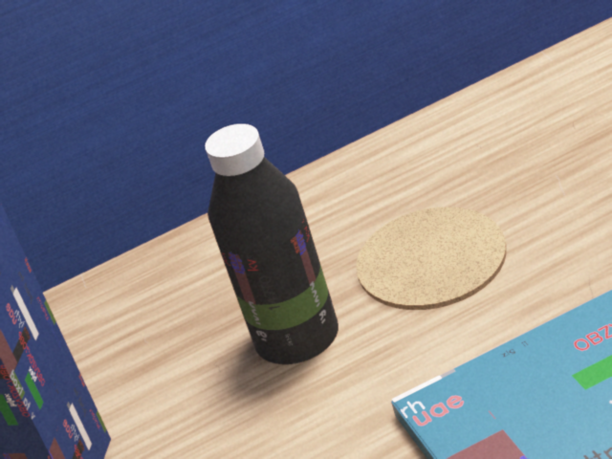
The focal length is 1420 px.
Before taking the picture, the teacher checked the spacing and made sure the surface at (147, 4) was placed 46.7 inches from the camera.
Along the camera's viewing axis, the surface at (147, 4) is 46.7 inches out.
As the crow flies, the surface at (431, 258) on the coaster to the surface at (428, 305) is 1.8 inches.
